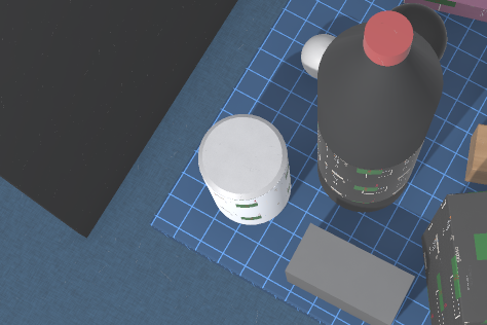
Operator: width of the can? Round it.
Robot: 7 centimetres wide.
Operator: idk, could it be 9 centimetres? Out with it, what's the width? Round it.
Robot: It's about 7 centimetres across.
